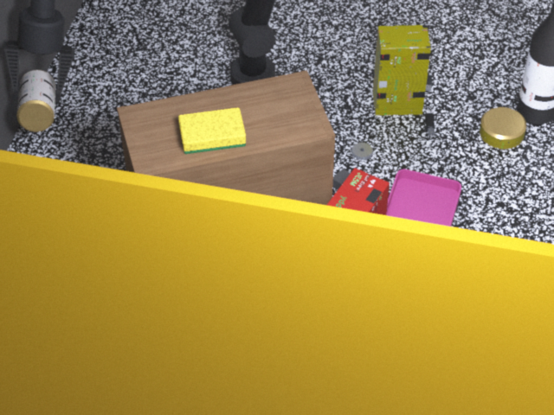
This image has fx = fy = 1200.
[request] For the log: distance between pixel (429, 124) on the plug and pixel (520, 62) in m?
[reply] 0.27 metres
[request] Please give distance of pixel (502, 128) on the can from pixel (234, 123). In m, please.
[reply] 0.62 metres
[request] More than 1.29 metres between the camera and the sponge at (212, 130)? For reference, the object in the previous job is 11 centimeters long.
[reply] yes
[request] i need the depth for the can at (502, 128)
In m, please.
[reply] 2.25 metres
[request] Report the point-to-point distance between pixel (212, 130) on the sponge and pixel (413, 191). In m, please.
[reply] 0.49 metres
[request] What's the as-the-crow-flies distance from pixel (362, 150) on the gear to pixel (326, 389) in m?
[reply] 0.58 metres
